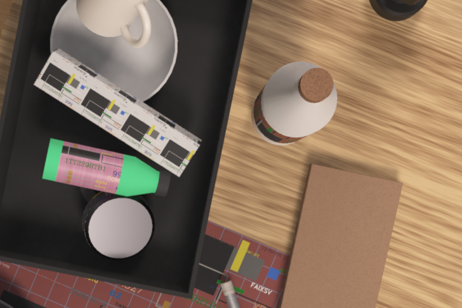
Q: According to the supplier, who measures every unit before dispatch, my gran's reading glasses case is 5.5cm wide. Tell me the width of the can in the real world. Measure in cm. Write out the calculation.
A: Distance from the camera ≈ 103.4 cm
Opposite edges: (82, 223), (154, 230)
Size in pixels = √((154 - 82)² + (230 - 223)²) = 72 px
Focal length ≈ 860 px
Actual size = distance from the camera · size in pixels / focal length = 103.4 · 72 / 860 = 8.7 cm
